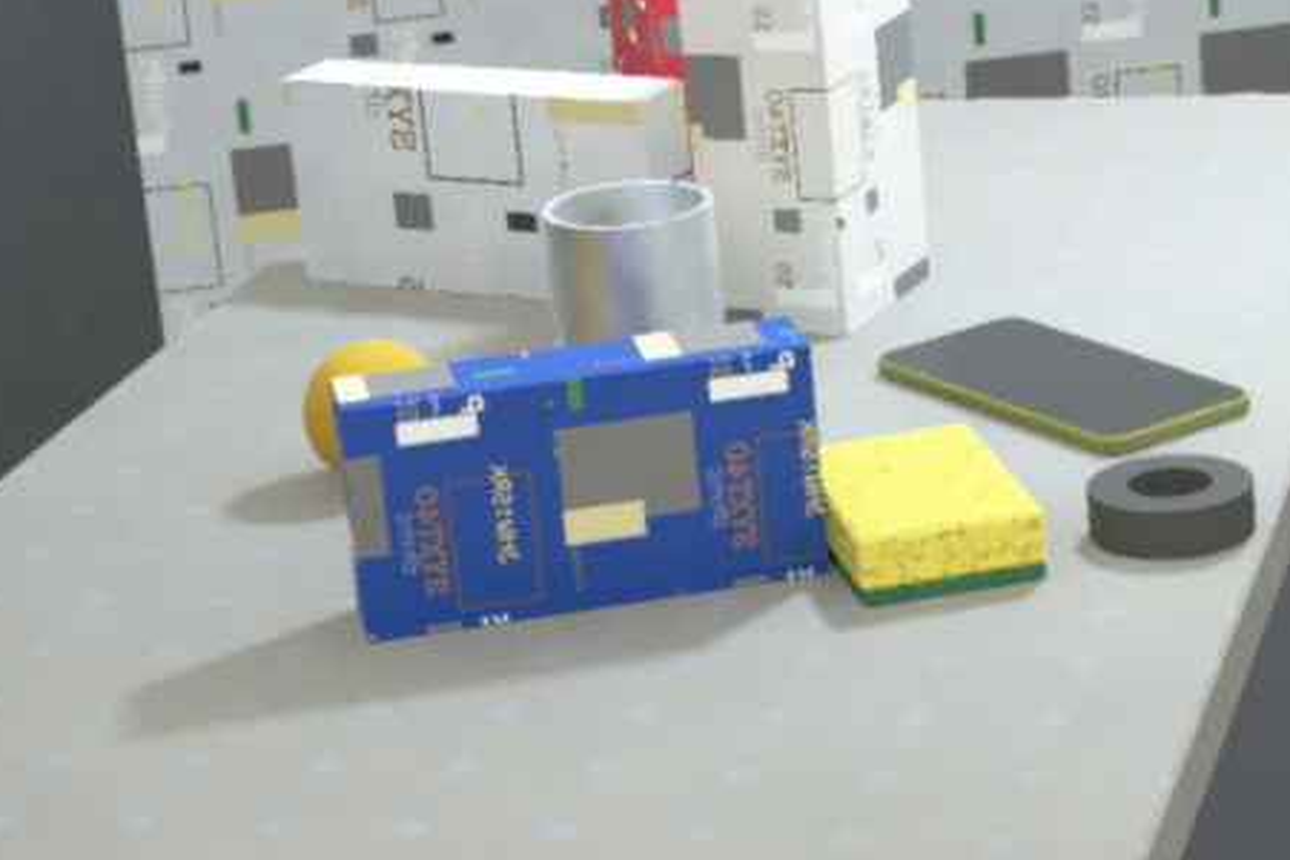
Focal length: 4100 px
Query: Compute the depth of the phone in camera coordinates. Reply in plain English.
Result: The camera sees the phone at a depth of 1.66 meters.
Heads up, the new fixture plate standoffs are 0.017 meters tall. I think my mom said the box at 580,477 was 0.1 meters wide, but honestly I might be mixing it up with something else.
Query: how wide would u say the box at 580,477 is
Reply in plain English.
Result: The width across the box at 580,477 works out to 0.09 meters.
